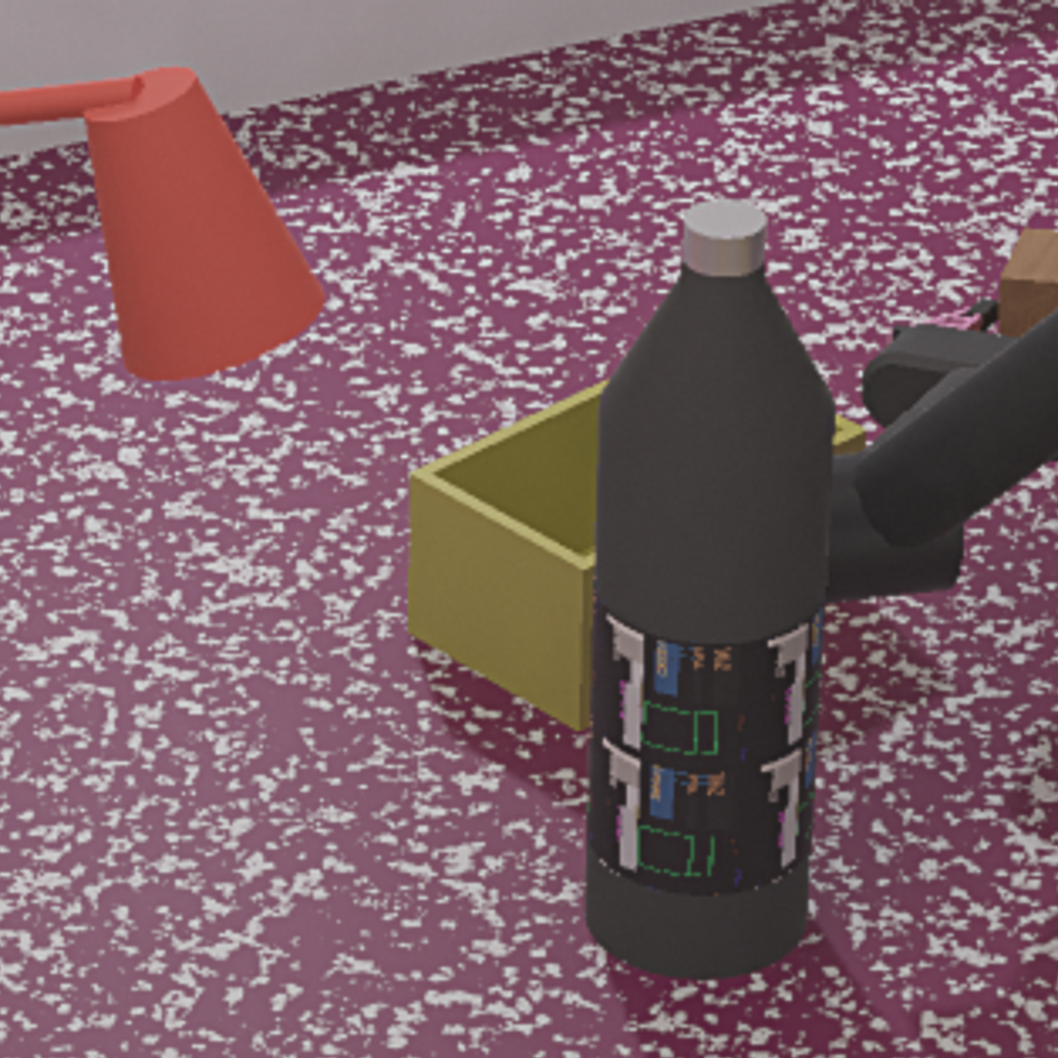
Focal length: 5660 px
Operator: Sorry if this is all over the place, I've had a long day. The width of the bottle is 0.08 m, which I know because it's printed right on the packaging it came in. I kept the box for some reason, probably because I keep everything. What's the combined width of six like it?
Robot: 0.48 m
